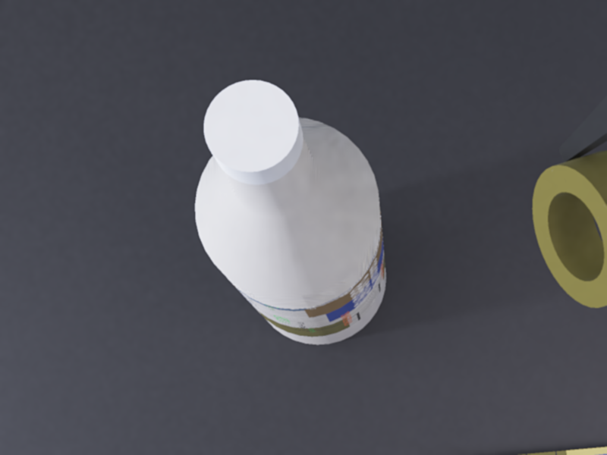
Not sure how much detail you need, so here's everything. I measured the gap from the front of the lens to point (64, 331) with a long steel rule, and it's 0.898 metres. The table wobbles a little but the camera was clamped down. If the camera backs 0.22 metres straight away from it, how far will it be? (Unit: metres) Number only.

1.118

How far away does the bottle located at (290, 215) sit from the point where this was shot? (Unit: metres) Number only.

0.576

